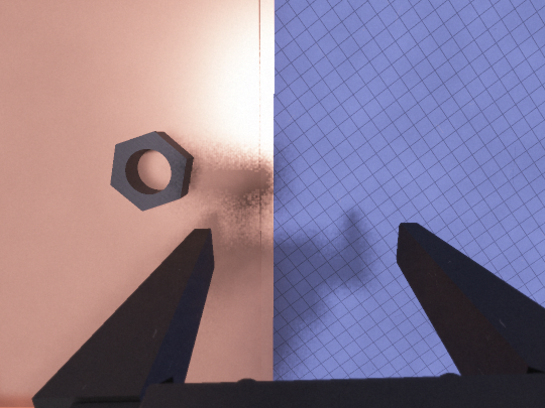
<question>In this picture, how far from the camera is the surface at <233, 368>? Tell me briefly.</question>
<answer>Roughly 0.257 meters from the viewpoint.</answer>
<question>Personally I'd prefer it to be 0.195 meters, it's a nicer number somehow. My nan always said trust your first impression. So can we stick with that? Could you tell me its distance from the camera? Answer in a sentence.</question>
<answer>It's about 0.257 meters away.</answer>
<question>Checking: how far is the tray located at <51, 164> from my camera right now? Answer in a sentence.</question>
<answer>It's 0.235 meters away.</answer>
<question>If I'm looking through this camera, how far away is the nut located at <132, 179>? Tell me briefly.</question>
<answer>0.223 meters.</answer>
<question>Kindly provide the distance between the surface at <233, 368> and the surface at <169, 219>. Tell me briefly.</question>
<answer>About 0.106 meters, straight-line.</answer>
